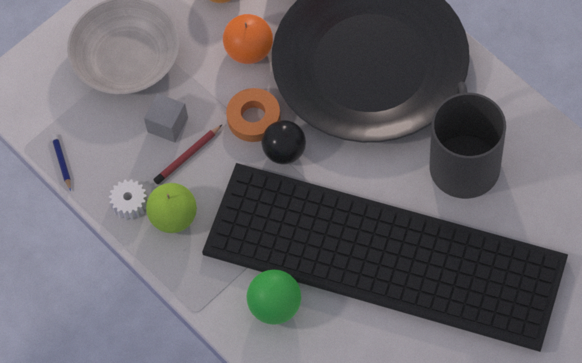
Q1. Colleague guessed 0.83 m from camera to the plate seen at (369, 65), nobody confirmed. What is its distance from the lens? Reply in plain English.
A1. The camera is 2.24 m from the plate seen at (369, 65).

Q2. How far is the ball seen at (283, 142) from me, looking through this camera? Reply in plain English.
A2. Maybe 2.14 m.

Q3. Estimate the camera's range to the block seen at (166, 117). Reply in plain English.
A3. I'd say 2.18 m.

